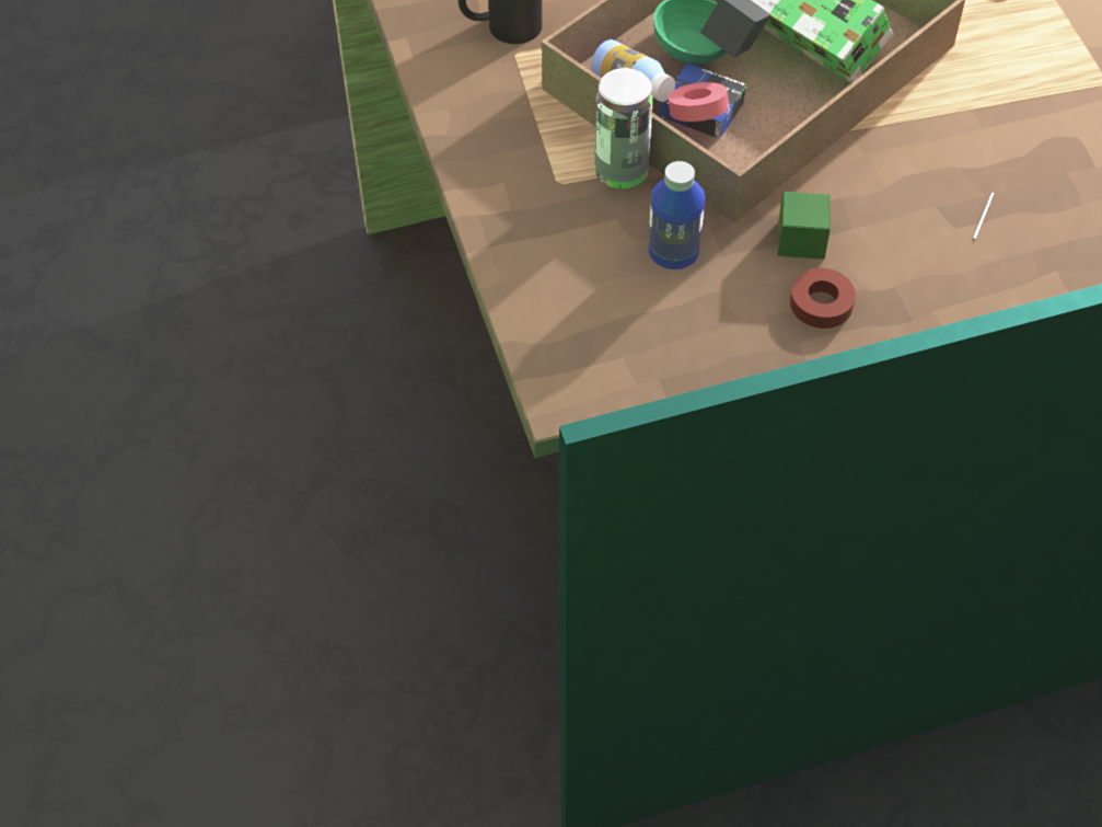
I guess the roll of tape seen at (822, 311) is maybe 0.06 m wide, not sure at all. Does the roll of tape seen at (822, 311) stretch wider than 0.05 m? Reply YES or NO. YES
